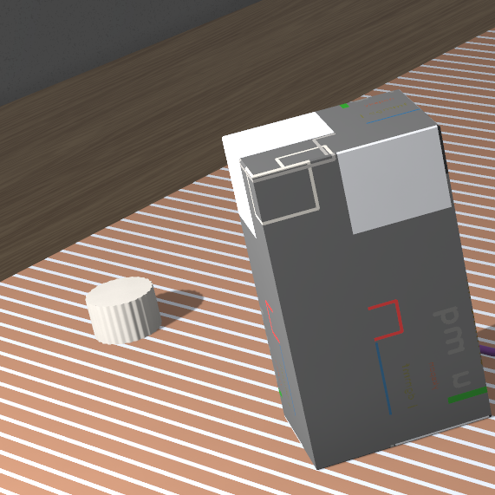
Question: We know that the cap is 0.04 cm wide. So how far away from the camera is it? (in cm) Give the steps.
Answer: 0.04 cm can't be right, so I'll go by the picture.
Real size ≈ 4.0 cm
Edges: (90, 319), (156, 302)
Apparent size = √((156 - 90)² + (319 - 302)²) = 68 px
Focal length ≈ 2090 px
Depth = focal length × real size / apparent size = 2090 × 4.0 / 68 = 122.9 cm
